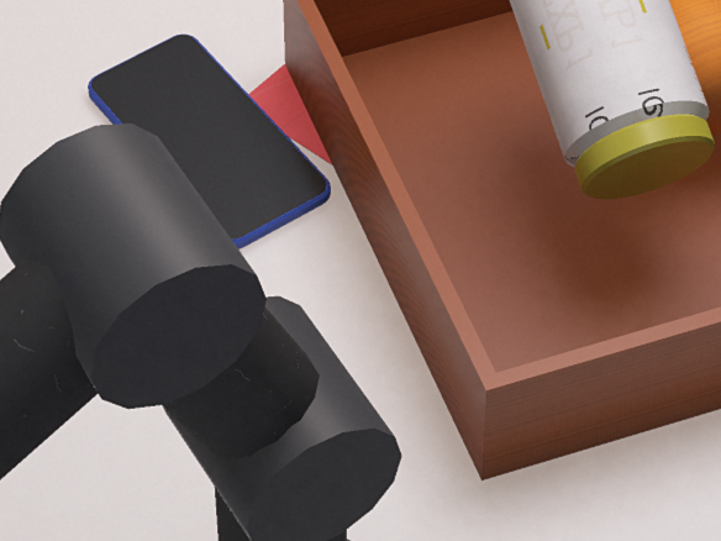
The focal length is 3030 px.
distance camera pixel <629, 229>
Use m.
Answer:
1.6m
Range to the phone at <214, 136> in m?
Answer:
1.64m
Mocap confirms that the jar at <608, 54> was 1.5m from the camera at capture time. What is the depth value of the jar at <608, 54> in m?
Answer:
1.5m
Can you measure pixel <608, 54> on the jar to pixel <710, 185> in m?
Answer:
0.14m
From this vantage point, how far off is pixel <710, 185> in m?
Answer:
1.61m
